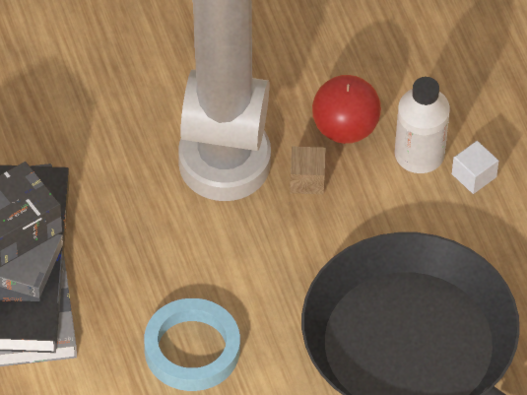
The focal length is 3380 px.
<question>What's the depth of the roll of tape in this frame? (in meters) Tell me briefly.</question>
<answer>It's about 3.7m away.</answer>
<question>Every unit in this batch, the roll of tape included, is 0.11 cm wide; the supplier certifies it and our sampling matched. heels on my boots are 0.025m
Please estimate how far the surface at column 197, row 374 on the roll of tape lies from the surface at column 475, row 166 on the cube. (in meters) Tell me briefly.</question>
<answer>Estimated: 0.41m.</answer>
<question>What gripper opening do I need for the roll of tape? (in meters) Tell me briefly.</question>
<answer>About 0.11m, going by the photo. Is 0.11 cm a typo?</answer>
